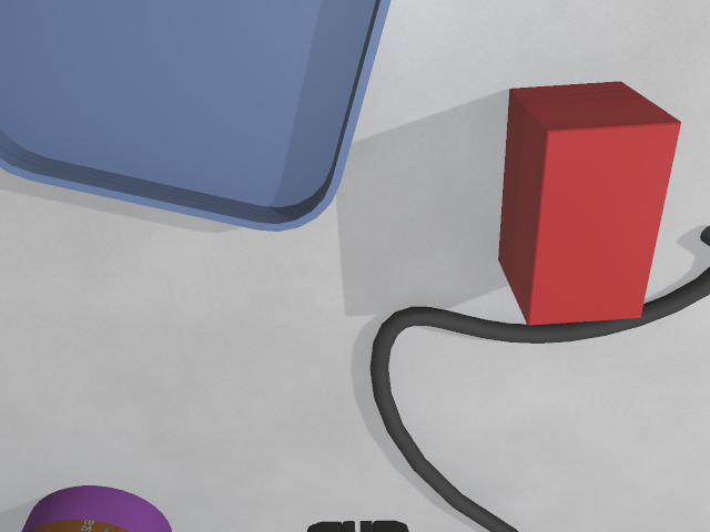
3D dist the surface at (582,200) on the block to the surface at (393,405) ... 102 millimetres
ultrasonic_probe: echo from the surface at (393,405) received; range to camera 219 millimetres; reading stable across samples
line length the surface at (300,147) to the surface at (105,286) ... 76 millimetres
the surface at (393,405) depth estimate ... 219 millimetres
